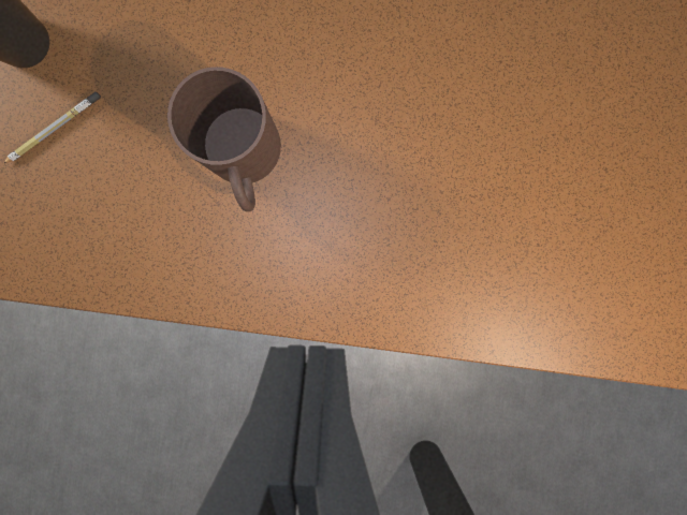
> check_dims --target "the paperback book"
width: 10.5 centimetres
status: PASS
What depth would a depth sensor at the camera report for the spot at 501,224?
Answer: ~40.7 centimetres.
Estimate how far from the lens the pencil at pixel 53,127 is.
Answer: ~39.2 centimetres.
